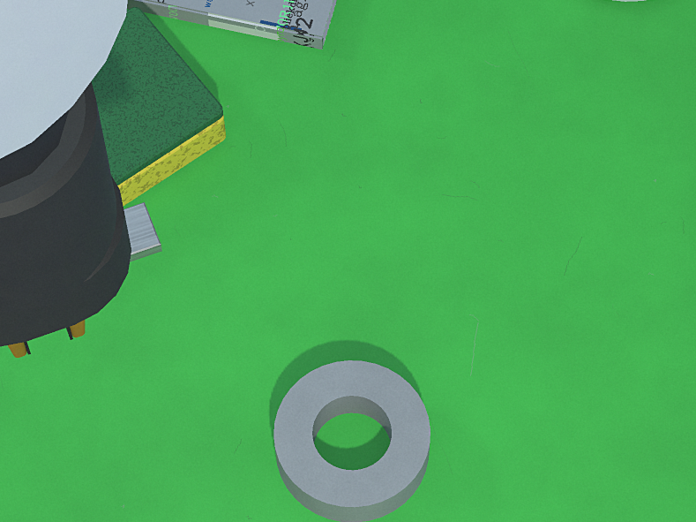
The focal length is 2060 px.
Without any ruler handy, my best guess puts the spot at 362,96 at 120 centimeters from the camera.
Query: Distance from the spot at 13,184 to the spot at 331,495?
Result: Around 26.8 centimeters
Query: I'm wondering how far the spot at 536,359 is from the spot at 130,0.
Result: Around 24.8 centimeters
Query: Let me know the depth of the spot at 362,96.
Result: Around 91.7 centimeters
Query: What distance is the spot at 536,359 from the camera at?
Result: Around 86.1 centimeters
